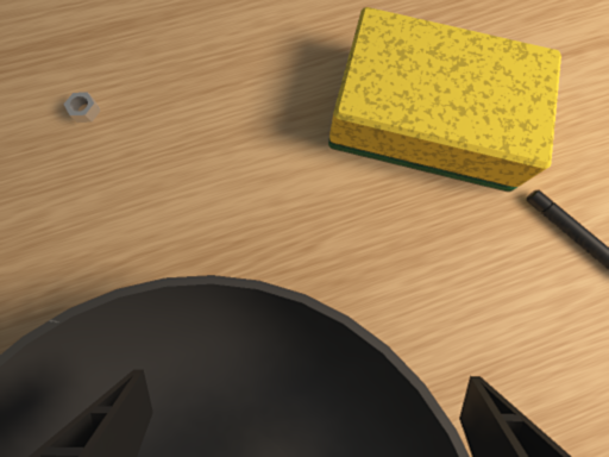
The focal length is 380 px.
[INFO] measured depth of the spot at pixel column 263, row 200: 0.18 m
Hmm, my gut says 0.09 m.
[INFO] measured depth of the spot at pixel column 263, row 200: 0.18 m
